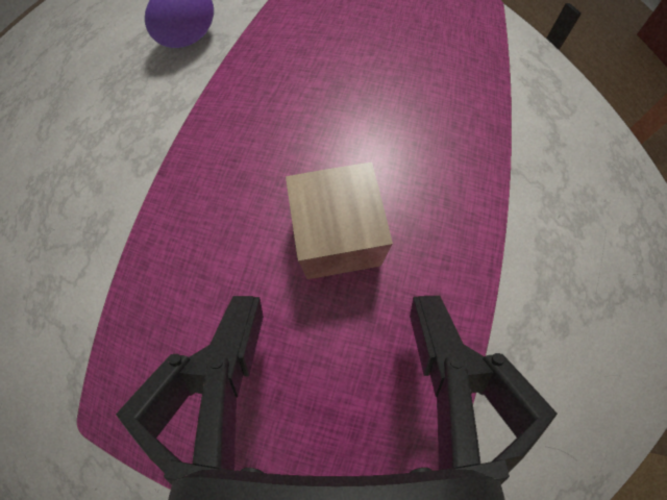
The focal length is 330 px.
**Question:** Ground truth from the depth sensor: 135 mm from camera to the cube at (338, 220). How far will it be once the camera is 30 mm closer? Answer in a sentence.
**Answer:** That comes to 105 mm.

